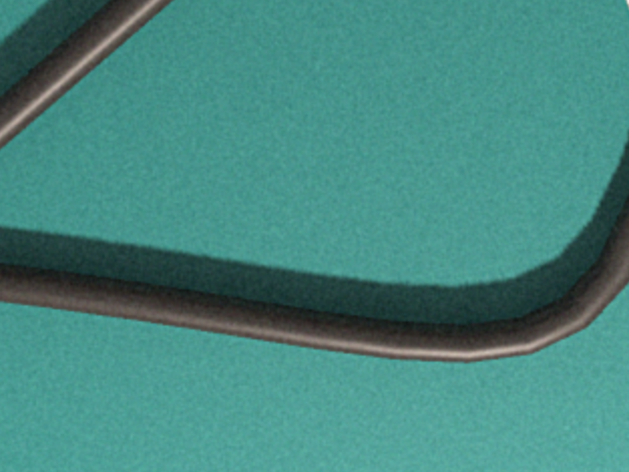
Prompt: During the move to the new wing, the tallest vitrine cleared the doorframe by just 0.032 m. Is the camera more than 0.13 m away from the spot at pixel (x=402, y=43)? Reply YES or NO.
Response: YES

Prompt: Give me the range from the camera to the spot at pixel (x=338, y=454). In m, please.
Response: 0.212 m

